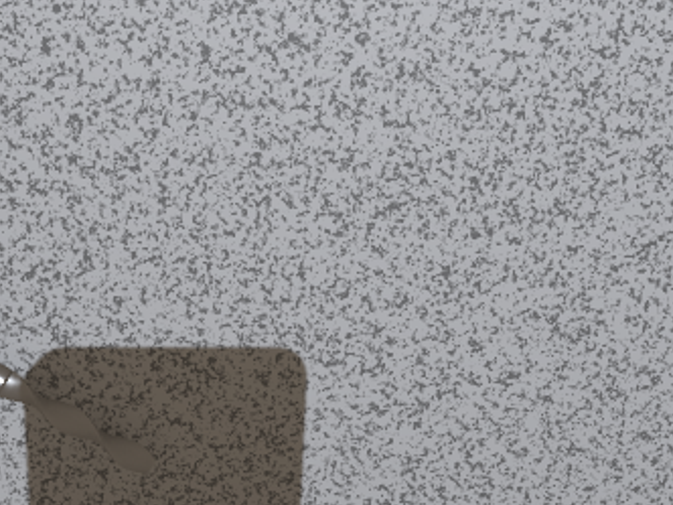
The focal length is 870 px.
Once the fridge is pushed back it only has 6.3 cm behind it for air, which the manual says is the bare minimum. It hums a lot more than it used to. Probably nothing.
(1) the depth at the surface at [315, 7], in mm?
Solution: 194
